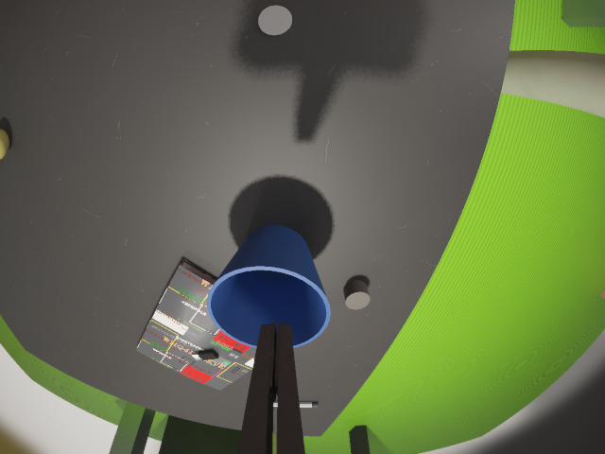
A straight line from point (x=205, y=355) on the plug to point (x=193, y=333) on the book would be 0.039 m long.
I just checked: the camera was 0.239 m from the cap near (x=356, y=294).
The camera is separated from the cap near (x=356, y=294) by 0.239 m.
